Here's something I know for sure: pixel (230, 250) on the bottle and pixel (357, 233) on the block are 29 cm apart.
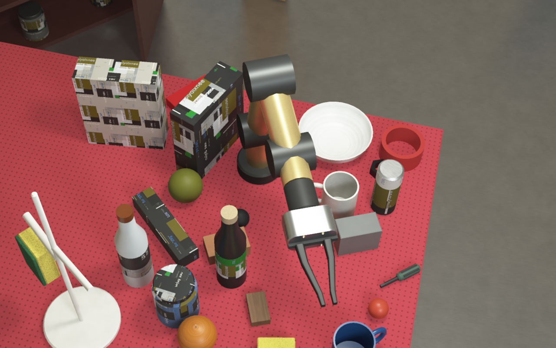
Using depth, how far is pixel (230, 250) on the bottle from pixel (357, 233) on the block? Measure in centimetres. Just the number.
29
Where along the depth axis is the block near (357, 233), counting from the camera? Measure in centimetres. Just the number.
174
